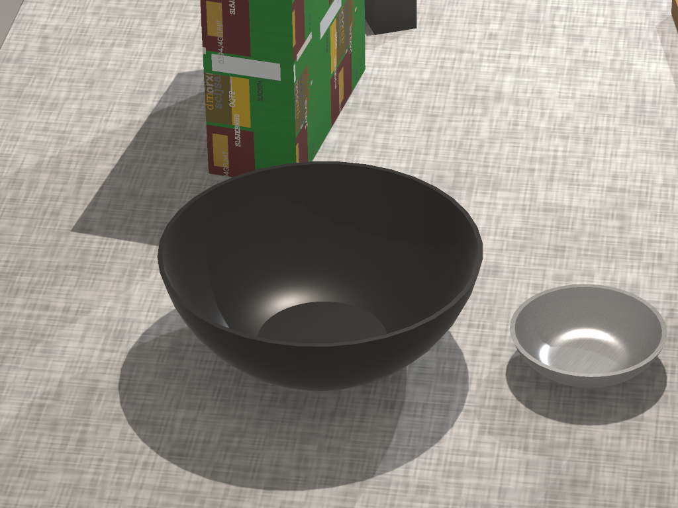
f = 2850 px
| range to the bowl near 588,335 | 1.7 m |
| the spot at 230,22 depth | 1.8 m |
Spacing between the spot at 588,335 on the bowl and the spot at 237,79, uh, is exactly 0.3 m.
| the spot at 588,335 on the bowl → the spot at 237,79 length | 0.3 m |
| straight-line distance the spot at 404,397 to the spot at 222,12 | 0.3 m |
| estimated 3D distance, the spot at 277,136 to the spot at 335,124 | 0.1 m |
